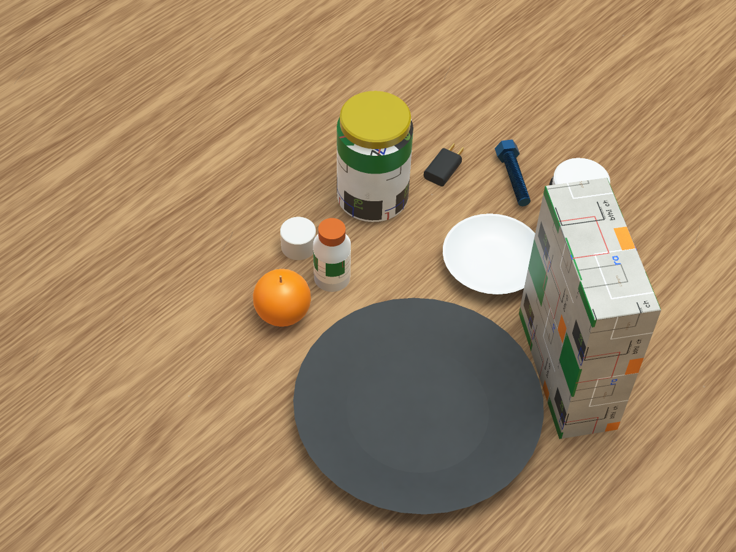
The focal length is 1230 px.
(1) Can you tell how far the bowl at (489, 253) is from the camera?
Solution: I'd say 1448 mm.
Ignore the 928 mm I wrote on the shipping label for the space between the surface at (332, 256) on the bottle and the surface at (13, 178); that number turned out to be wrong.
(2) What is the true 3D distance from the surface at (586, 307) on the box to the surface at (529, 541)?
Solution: About 256 mm apart.
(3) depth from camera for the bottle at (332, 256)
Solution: 1364 mm from the camera.
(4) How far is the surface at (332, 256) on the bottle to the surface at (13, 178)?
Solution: My estimate is 430 mm.
